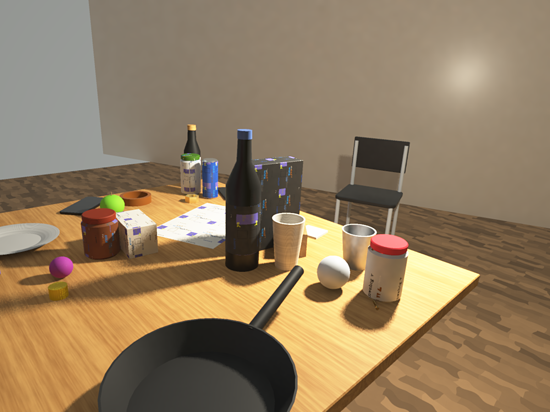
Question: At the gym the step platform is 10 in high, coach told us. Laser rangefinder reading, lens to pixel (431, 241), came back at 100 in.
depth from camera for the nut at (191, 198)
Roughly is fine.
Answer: 38 in.

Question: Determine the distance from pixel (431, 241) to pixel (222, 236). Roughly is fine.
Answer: 83 in.

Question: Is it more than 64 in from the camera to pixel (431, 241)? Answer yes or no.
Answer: Yes.

